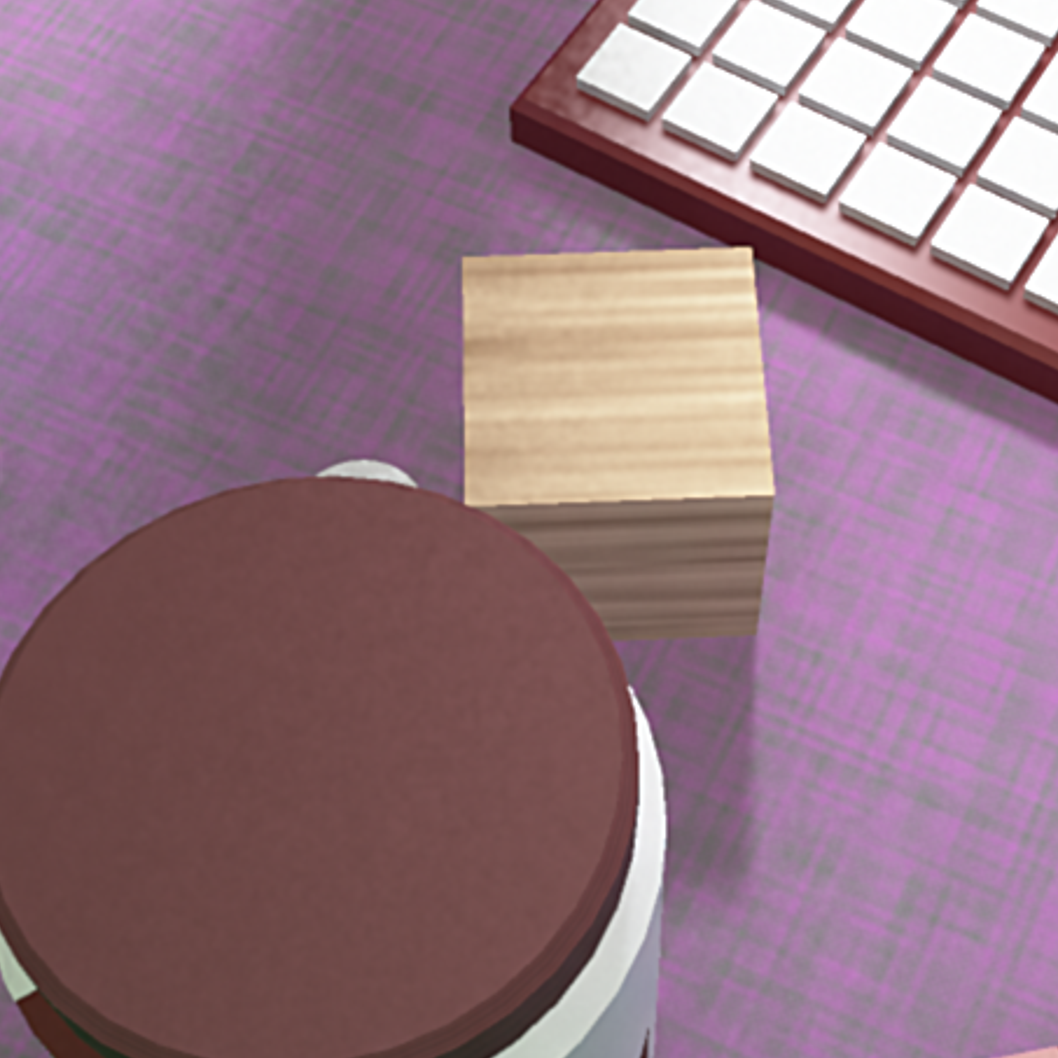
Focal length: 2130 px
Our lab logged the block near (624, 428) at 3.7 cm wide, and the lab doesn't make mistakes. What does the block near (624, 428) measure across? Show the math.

Physical size = 3.7 cm (given)
There's nothing to calculate: the width is 3.7 cm.
